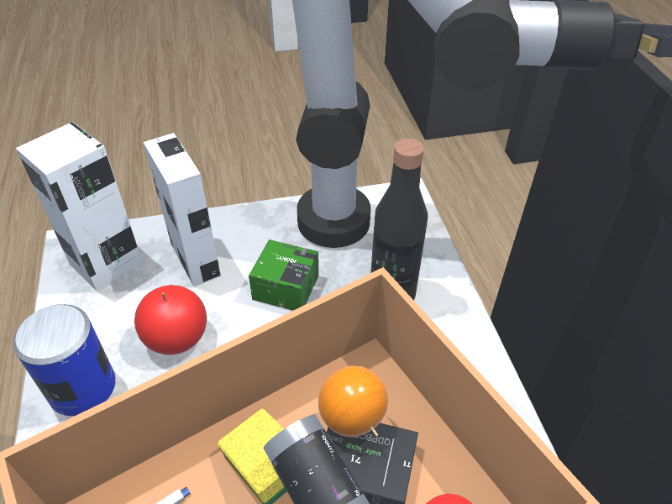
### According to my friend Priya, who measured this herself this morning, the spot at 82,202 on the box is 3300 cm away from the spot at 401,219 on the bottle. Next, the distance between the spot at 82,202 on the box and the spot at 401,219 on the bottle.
That 3300 cm doesn't fit this picture. I'd estimate 36.5 cm.

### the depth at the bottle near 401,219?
Approx. 66.4 cm.

